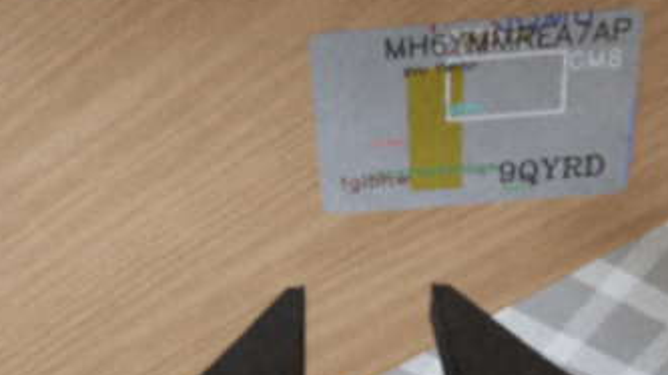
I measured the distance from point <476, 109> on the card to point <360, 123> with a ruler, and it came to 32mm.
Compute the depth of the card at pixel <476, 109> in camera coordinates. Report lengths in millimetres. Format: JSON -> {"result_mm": 199}
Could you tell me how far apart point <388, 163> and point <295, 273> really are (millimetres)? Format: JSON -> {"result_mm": 46}
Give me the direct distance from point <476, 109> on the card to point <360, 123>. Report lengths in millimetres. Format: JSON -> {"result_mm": 32}
